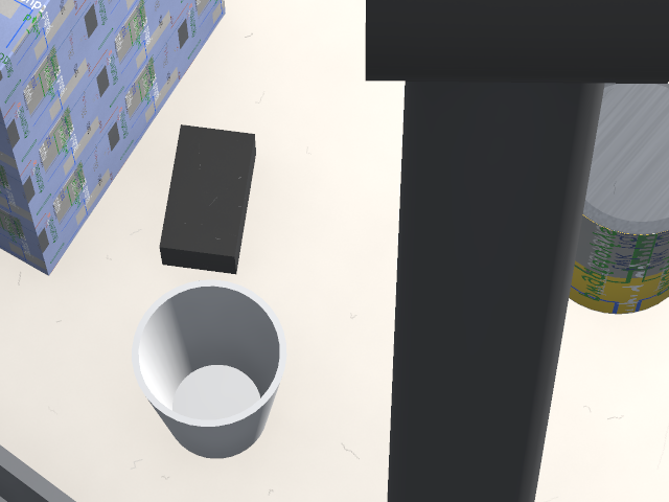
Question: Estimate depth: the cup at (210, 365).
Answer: About 1247 millimetres

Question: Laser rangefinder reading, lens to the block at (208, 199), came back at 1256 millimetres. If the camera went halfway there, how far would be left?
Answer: 628 millimetres

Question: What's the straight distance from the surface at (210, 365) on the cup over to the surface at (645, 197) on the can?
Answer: About 222 millimetres

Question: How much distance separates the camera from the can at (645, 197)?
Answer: About 1162 millimetres

